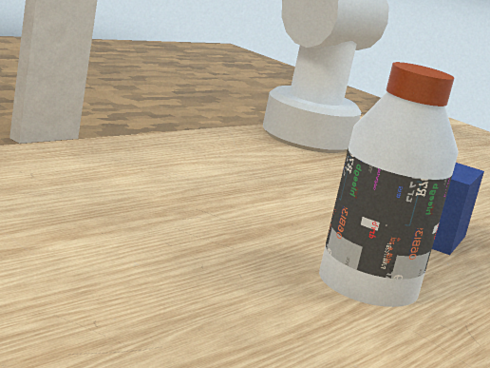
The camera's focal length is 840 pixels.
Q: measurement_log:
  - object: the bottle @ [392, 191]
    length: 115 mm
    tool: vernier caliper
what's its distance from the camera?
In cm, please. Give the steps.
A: Actual span = 11.5 cm (given)
Opposite edges: (365, 303), (424, 66)
Span in the image = sqrt((424 - 365)**2 + (303 - 66)**2) = 244 px
Distance = focal length * actual span / span in the image = 840 * 11.5 / 244 = 39.6 cm
